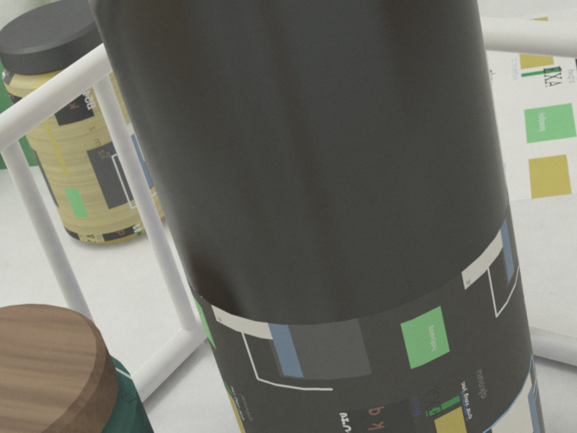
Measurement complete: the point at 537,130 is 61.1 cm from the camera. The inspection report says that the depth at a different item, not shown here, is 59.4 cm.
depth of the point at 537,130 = 61.1 cm
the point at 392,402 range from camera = 28 cm
